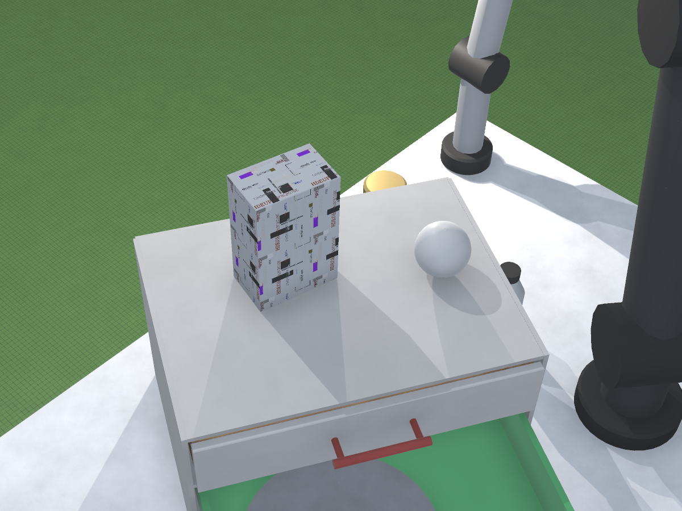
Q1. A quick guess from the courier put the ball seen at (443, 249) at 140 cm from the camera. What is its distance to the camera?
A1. 121.3 cm

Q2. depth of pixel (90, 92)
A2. 305.8 cm

